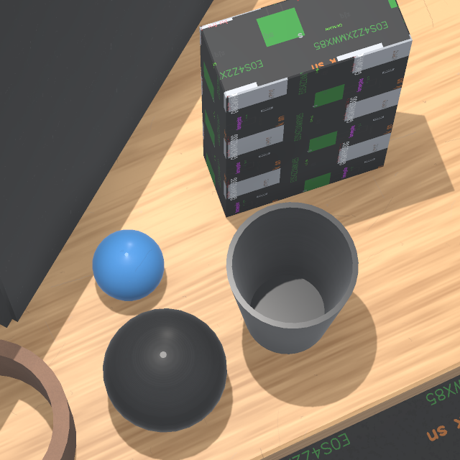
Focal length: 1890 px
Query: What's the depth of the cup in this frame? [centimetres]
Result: 106.6cm
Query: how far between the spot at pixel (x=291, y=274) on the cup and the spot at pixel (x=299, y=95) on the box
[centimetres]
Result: 15.6cm
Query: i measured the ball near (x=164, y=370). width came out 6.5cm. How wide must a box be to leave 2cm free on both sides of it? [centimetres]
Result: 10.5cm
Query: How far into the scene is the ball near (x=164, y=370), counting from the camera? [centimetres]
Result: 98.9cm
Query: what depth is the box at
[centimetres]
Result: 94.7cm
